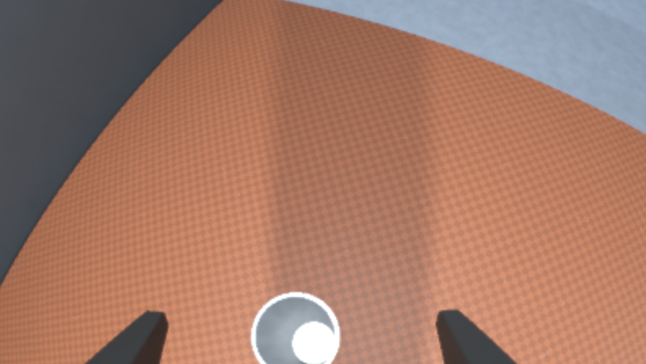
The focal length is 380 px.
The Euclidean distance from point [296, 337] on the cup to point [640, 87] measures 1939 mm.
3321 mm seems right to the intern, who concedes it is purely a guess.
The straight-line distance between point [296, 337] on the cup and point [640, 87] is 1939 mm.
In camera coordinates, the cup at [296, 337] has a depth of 387 mm.
